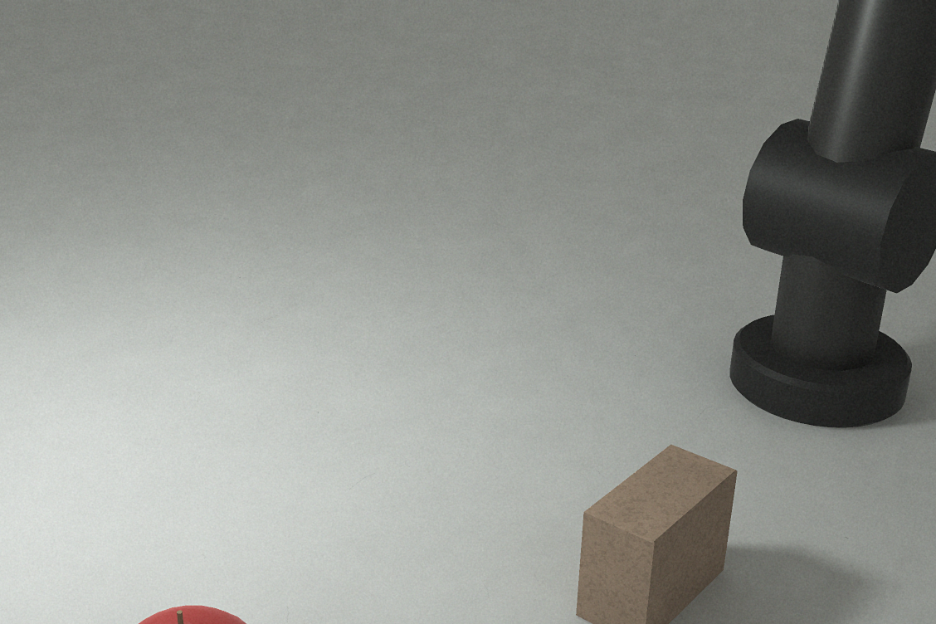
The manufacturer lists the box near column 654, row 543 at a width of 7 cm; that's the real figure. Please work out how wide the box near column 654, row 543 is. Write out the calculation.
Actual span: about 7.0 cm (as stated)
So the width is 7.0 cm.
